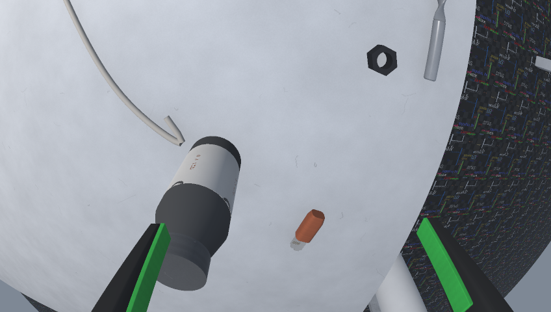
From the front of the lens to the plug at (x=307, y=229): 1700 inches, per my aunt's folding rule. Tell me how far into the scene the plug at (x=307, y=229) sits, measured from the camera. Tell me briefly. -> That 1700 inches doesn't fit this picture. I'd estimate 8.6 inches.
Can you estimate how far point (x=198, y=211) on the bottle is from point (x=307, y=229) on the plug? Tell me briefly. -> Roughly 5 inches in a straight line.
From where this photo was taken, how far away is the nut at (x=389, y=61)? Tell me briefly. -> Close to 6.3 inches.
